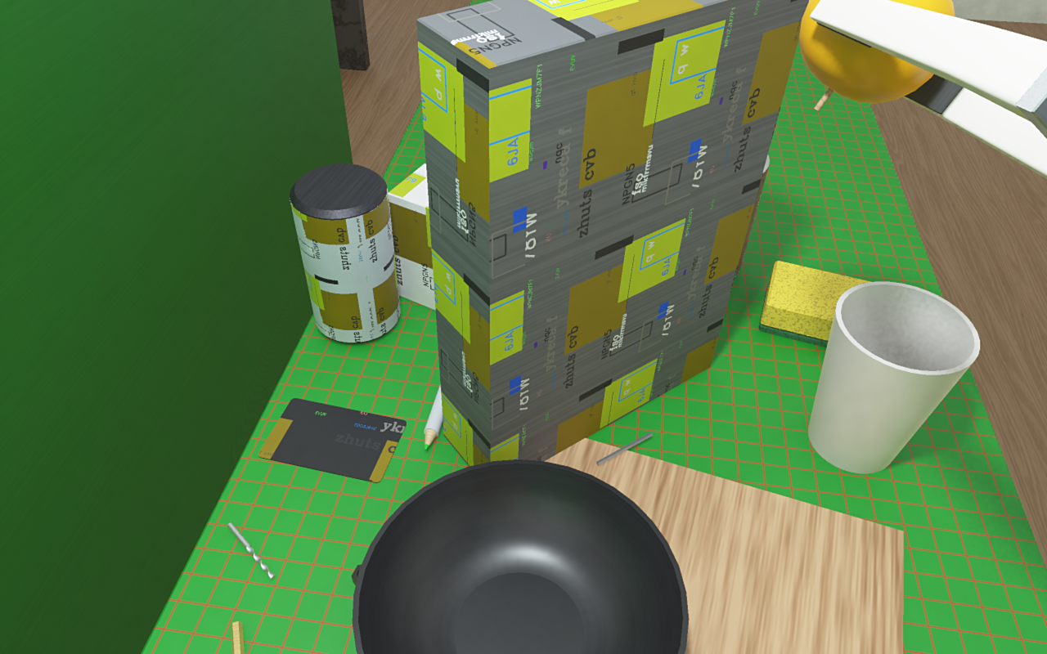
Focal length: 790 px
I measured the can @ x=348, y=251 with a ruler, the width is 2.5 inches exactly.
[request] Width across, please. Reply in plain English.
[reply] It's 2.5 inches.
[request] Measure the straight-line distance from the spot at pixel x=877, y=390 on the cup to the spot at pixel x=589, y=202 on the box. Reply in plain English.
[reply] It comes to 8.3 inches.
